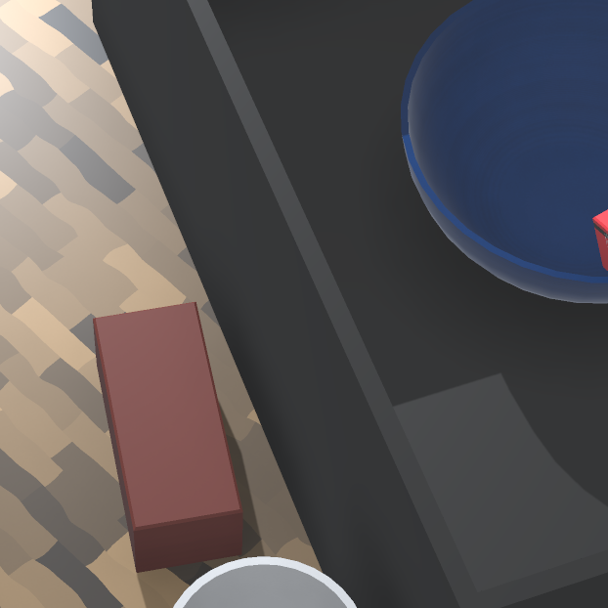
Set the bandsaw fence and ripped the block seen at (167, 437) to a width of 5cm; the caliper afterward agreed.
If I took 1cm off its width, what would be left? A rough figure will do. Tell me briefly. Going by the figure you gave, it's 4cm.
